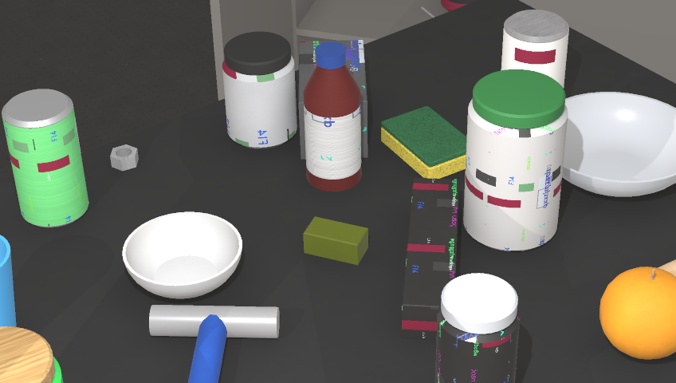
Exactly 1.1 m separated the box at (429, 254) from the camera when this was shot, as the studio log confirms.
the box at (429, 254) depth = 1.1 m.
